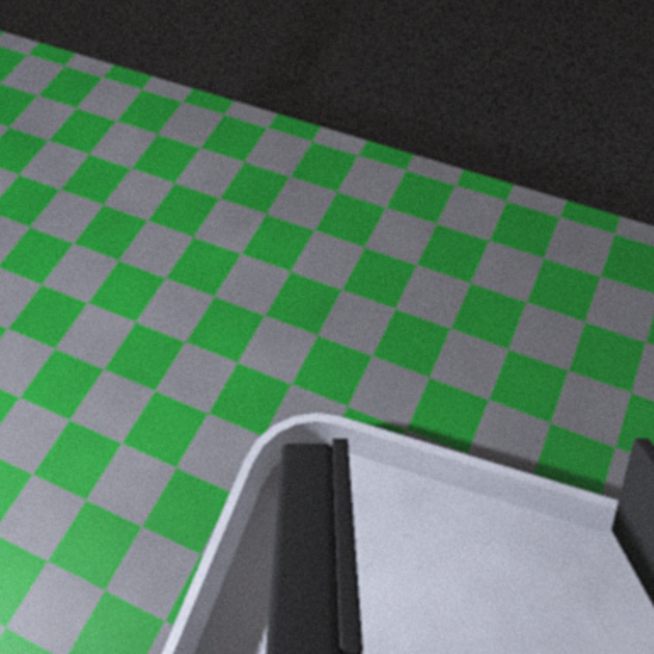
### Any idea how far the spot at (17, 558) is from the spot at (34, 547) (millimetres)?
Roughly 9 mm.

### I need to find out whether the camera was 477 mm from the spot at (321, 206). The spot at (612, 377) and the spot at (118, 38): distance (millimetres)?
I'd say 1487 mm.

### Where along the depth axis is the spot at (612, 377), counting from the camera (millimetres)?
Approximately 367 mm.

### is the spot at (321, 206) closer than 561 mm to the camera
Yes

